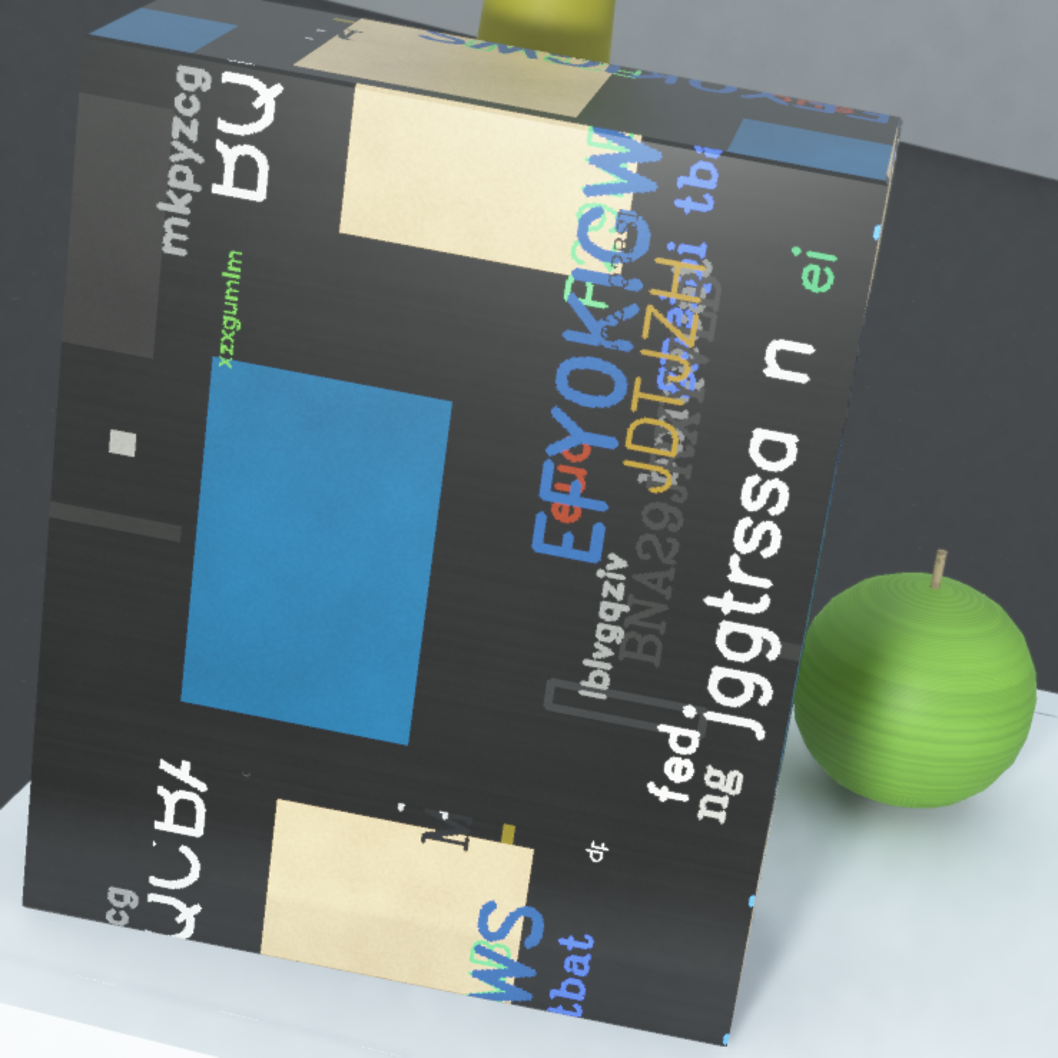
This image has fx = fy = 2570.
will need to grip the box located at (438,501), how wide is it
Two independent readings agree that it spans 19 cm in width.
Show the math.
Physical size = 19.0 cm (your figure)
No estimate is needed, so the answer is 19.0 cm.
